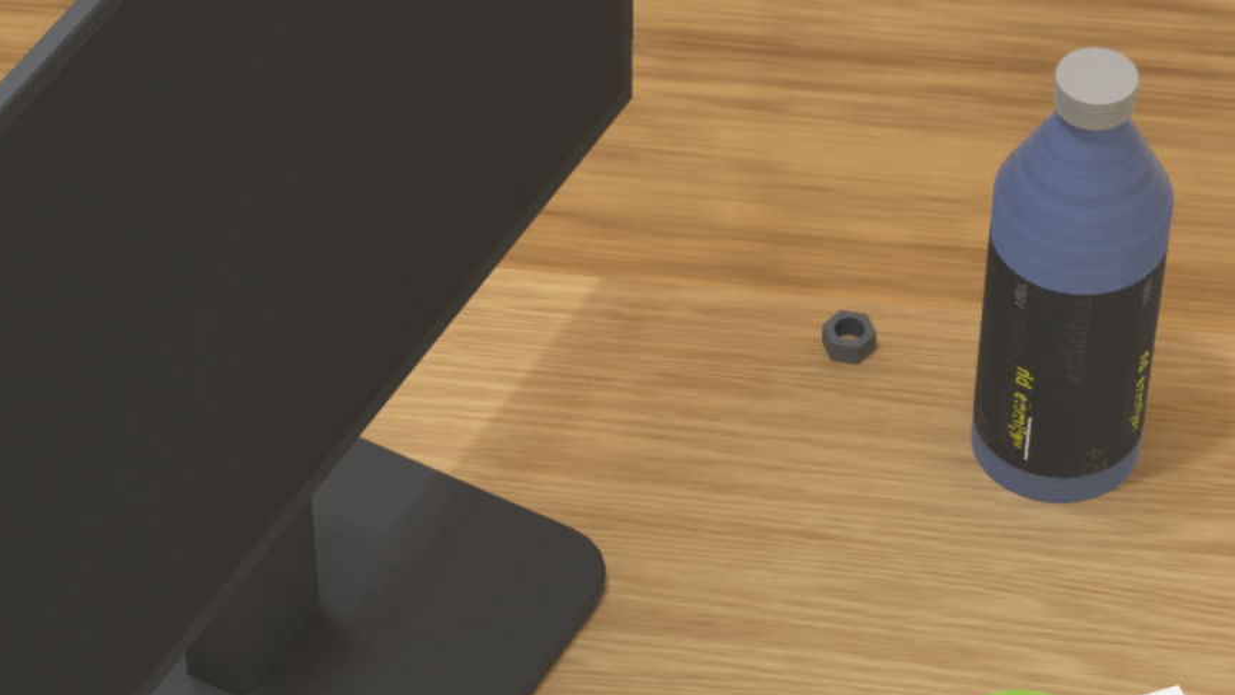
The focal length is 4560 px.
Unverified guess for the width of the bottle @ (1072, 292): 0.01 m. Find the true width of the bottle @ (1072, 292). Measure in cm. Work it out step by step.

Depth: about 172.0 cm
Opposite edges: (986, 265), (1162, 285)
Span in pixels = sqrt((1162 - 986)^2 + (285 - 265)^2) = 177 px
Real span = depth * span in pixels / focal length = 172.0 * 177 / 4560 = 6.7 cm
